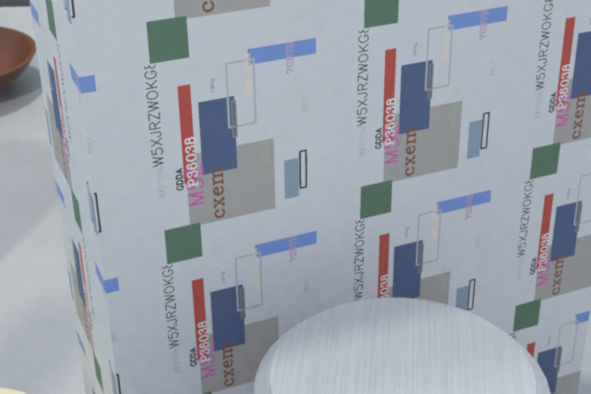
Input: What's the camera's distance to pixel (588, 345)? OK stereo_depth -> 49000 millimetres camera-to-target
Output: About 448 millimetres, going by the photo. Is 49000 millimetres a typo?
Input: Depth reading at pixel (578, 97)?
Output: 326 millimetres
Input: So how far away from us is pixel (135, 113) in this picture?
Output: 268 millimetres
